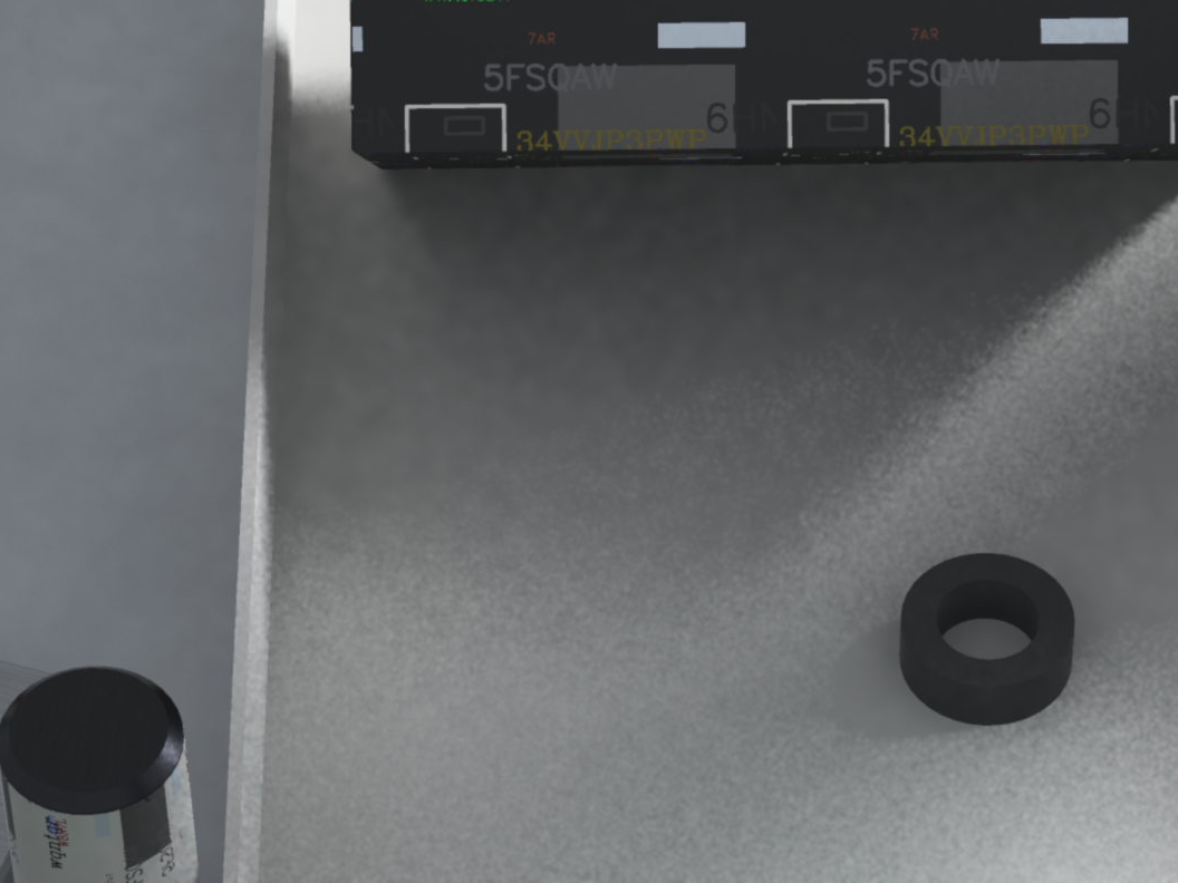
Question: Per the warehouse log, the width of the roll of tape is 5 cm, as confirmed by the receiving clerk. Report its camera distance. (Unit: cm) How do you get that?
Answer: True size = 5.0 cm (your figure)
Opposite edges: (901, 636), (1072, 642)
Size in pixels = √((1072 - 901)² + (642 - 636)²) = 171 px
Focal length ≈ 6110 px
Depth = focal length × true size / size in pixels = 6110 × 5.0 / 171 = 178.7 cm
